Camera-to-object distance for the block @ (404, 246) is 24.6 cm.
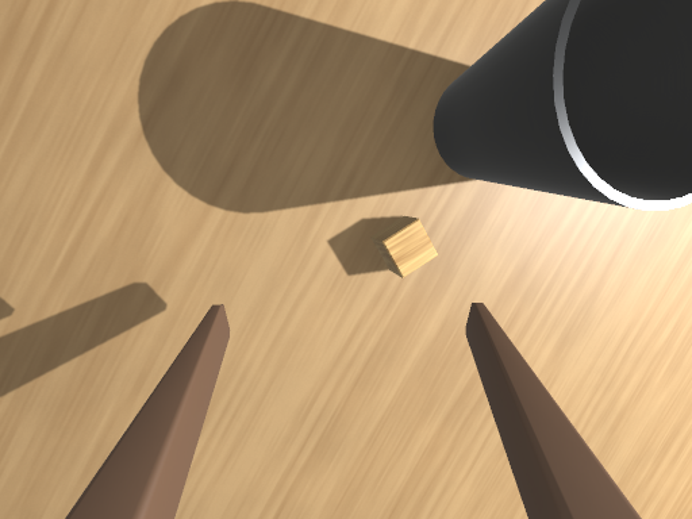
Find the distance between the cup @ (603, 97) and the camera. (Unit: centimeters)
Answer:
22
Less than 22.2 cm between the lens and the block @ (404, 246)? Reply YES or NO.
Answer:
NO.
